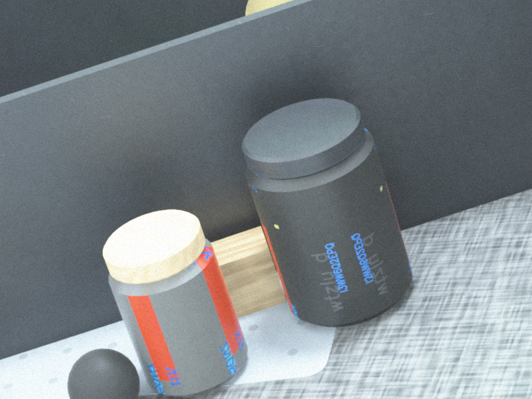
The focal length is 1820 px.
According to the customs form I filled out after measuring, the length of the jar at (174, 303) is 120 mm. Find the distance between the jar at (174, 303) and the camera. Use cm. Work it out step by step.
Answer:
Real size = 12.0 cm (as stated)
Edges: (142, 215), (209, 391)
Size in the image = sqrt((209 - 142)^2 + (391 - 215)^2) = 188 px
Depth = focal length * real size / size in the image = 1820 * 12.0 / 188 = 116.2 cm
